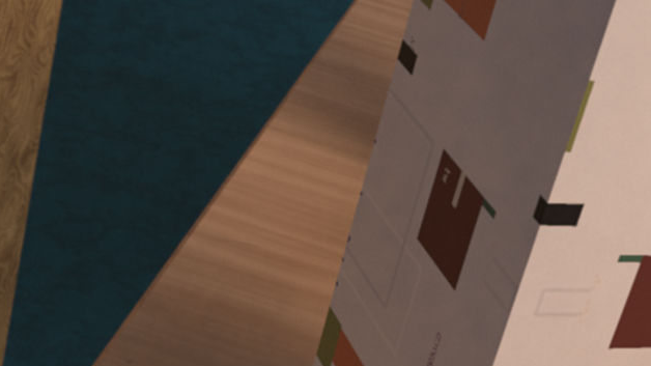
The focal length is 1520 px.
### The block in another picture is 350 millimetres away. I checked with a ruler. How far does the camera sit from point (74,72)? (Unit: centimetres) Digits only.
250

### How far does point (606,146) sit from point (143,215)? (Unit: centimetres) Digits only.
191

